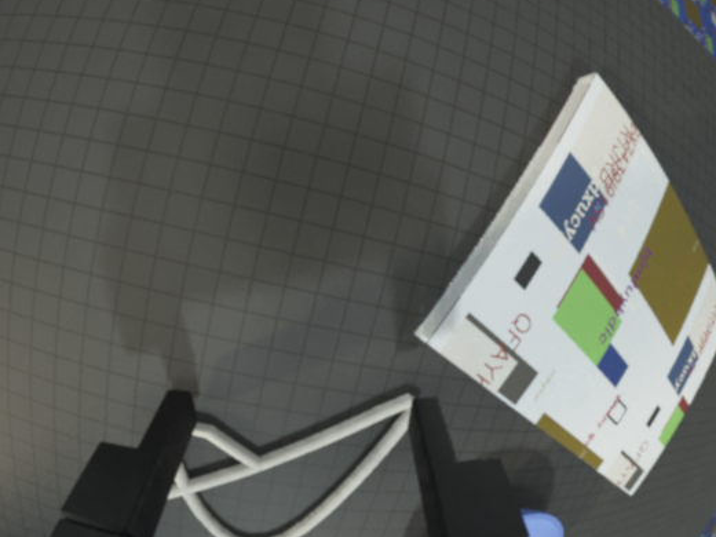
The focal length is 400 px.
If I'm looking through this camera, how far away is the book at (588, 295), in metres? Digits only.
0.146

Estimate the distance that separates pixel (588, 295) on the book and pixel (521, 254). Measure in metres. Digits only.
0.041

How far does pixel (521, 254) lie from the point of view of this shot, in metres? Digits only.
0.135

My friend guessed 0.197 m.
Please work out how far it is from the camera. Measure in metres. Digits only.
0.135

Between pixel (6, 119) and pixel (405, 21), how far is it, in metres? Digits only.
0.149

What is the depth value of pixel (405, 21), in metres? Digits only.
0.127

